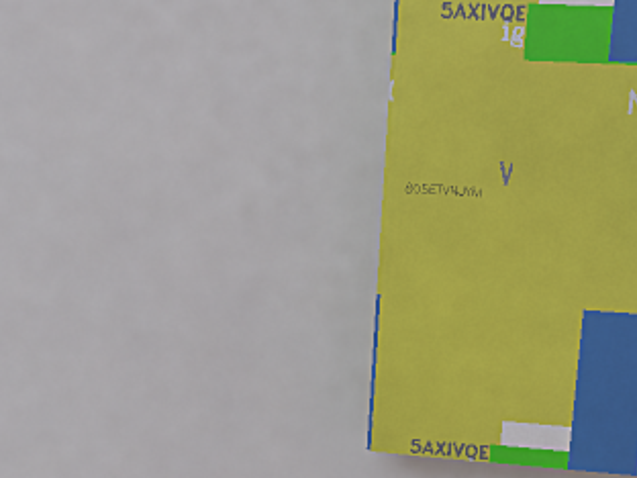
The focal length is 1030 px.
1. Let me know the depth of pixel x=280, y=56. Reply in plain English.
Maybe 10 inches.
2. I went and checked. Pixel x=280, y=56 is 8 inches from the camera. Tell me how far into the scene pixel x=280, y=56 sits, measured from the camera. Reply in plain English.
The depth is 8 inches.
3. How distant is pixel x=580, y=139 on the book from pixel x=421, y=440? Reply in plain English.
Straight line: 2.5 inches.
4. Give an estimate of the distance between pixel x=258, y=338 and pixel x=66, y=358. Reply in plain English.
Straight line: 1.6 inches.
